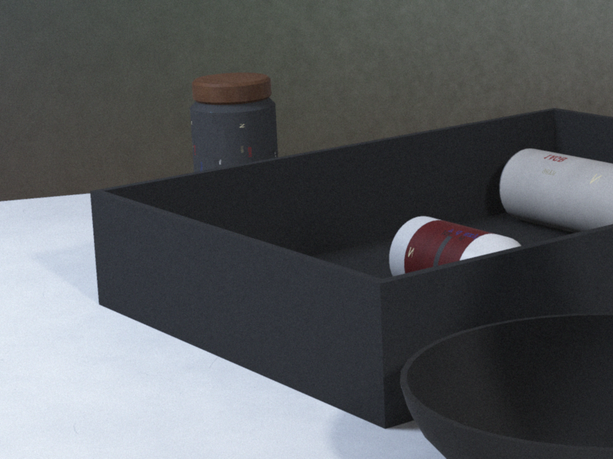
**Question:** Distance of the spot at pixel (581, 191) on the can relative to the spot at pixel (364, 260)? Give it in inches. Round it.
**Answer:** Roughly 6 in.

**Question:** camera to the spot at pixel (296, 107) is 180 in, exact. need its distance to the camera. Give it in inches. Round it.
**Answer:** Depth: 180 in.

